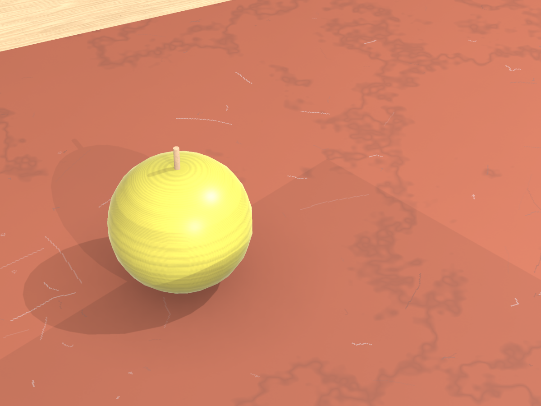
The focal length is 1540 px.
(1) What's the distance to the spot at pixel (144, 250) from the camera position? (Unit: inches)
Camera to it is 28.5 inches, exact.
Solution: 28.5 inches.
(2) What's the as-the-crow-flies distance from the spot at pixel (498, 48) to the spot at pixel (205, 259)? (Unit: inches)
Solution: 11.7 inches.
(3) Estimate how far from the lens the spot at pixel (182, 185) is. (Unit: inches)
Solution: 28.5 inches.
